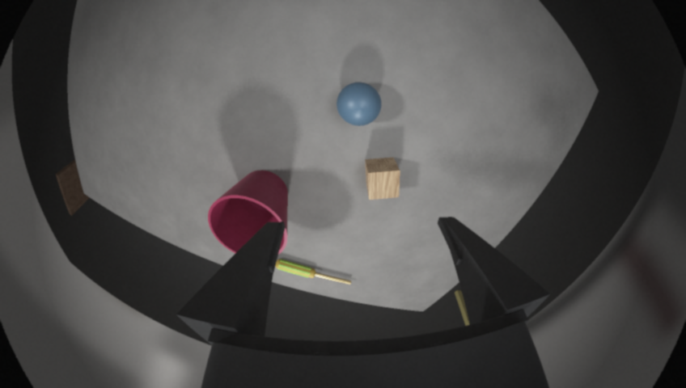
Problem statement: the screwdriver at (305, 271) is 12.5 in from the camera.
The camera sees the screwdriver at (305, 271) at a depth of 12.5 in.
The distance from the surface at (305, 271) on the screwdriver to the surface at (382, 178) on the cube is 7.5 in.
